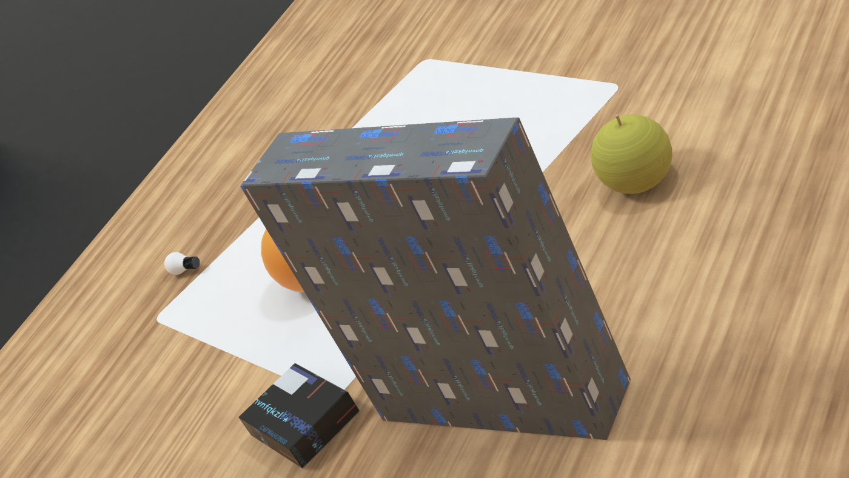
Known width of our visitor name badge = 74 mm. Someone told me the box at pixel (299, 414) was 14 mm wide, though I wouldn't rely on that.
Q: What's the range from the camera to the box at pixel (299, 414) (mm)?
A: 977 mm.
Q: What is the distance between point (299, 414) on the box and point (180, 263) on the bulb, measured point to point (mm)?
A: 306 mm.
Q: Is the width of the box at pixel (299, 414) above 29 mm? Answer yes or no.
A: Yes.
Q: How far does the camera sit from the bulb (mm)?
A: 1226 mm.
